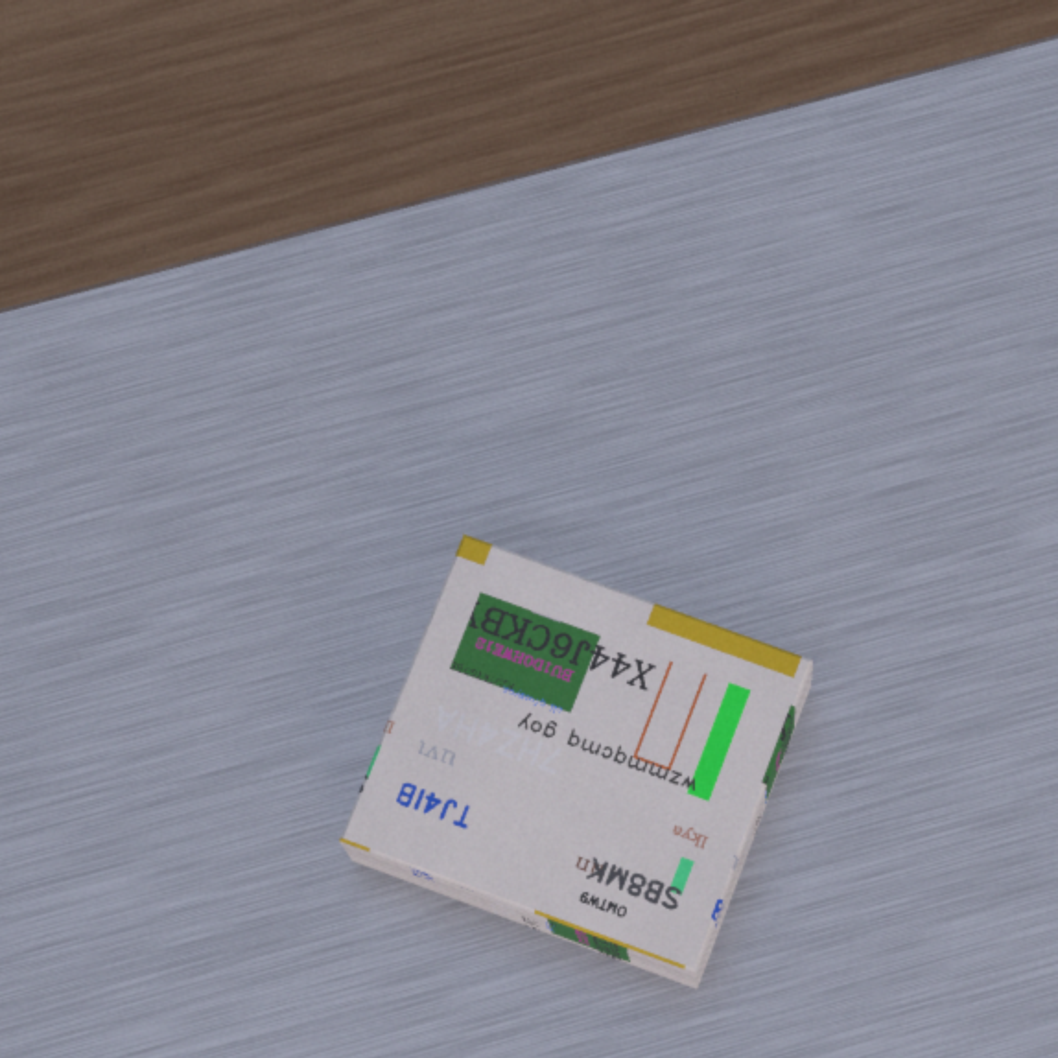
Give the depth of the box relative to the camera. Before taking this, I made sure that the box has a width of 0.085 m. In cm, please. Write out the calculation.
Real span ~ 8.5 cm (as stated)
Opposite edges: (400, 692), (756, 825)
Apparent span = sqrt((756 - 400)**2 + (825 - 692)**2) = 380 px
Focal length ~ 3340 px
Distance = focal length * real span / apparent span = 3340 * 8.5 / 380 = 74.7 cm
